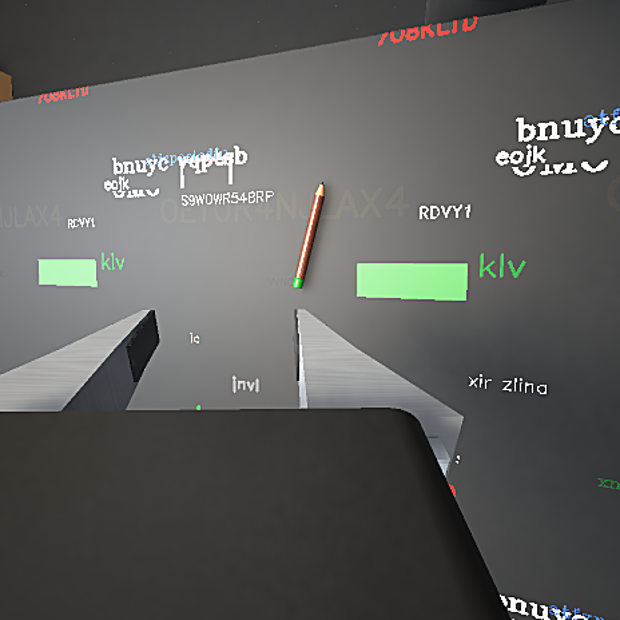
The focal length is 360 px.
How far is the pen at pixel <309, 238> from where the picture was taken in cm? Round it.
29
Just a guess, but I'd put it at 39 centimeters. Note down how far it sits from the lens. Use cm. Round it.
29
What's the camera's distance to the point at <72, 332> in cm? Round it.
38
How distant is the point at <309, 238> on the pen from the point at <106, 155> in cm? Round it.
23
